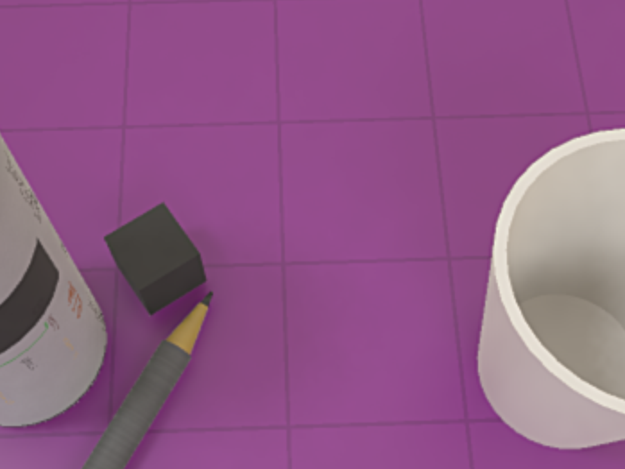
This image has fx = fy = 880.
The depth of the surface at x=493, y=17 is 343 mm.
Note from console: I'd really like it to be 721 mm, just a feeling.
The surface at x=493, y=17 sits 343 mm from the camera.
